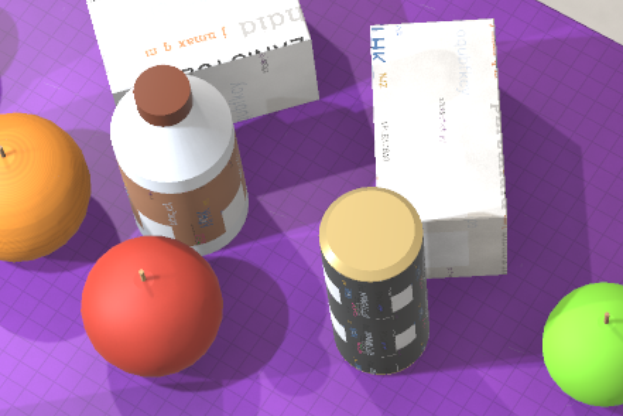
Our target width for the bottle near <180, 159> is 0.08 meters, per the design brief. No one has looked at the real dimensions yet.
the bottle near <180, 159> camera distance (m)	1.33
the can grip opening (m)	0.05
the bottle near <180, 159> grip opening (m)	0.06
